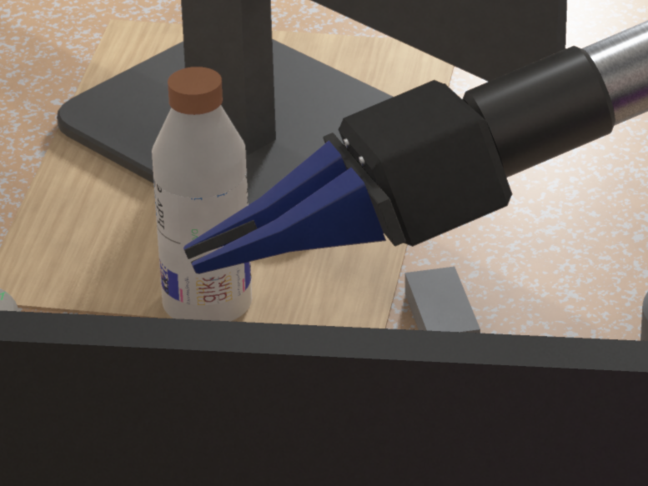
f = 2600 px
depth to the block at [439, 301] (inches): 59
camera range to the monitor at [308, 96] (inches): 66.7
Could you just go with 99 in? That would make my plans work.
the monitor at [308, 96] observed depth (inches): 66.7
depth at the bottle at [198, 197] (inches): 57.3
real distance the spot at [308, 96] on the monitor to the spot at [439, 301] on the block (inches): 9.7
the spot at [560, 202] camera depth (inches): 63.3
